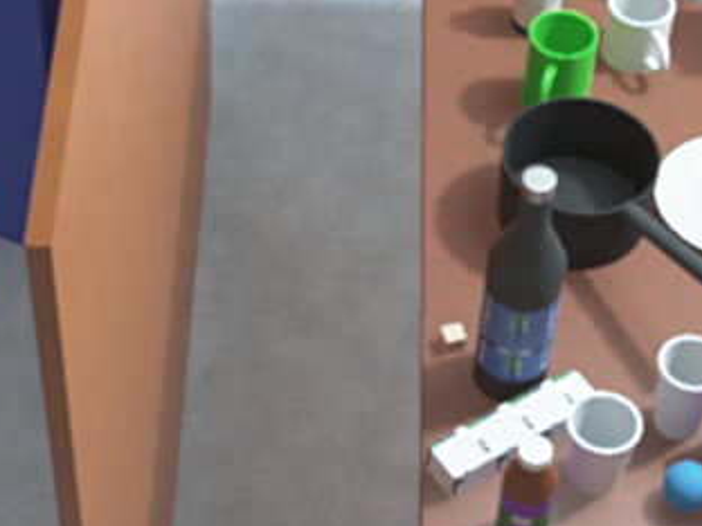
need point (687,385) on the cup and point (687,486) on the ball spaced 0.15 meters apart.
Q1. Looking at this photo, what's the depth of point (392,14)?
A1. roughly 3.76 meters

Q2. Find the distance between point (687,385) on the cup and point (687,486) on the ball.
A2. roughly 0.13 meters

